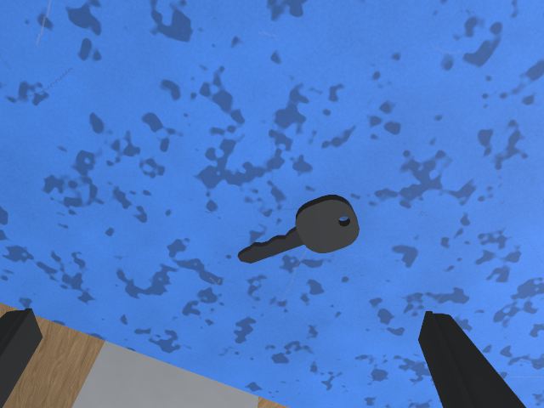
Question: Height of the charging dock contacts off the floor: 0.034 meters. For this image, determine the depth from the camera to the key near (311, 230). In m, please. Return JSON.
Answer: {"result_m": 0.148}

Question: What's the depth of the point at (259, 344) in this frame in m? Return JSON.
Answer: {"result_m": 0.182}

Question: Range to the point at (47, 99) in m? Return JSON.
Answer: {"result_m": 0.133}

